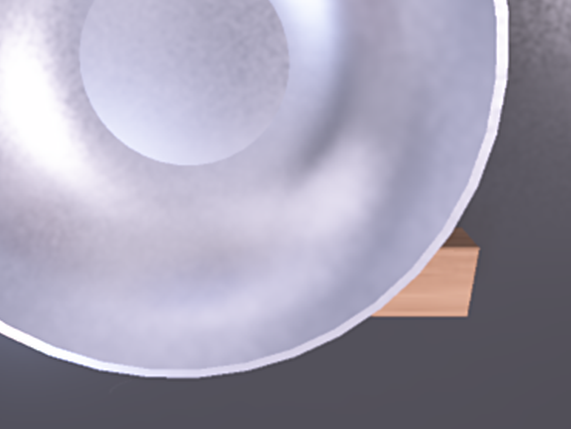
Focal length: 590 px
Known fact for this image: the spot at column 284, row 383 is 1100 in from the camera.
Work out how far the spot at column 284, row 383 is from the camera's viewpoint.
I think there's been a mix-up: it looks like 10.8 in, not 1100 in.

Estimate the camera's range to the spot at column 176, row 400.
10.7 in

